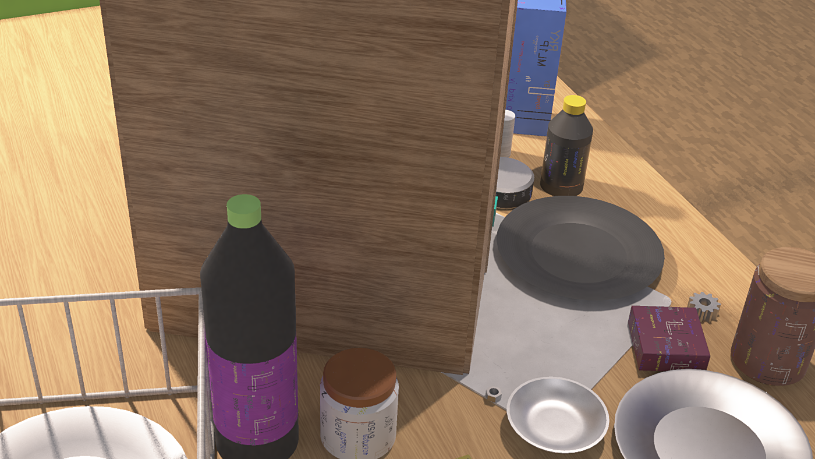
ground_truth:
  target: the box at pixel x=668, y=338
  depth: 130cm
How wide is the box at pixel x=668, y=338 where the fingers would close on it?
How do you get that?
Distance from the camera = 130.0 cm (as stated)
Edges: (631, 337), (705, 340)
Apparent size = √((705 − 631)² + (340 − 337)²) = 74 px
Focal length ≈ 1100 px
True size = distance from the camera × apparent size / focal length = 130.0 × 74 / 1100 = 8.7 cm
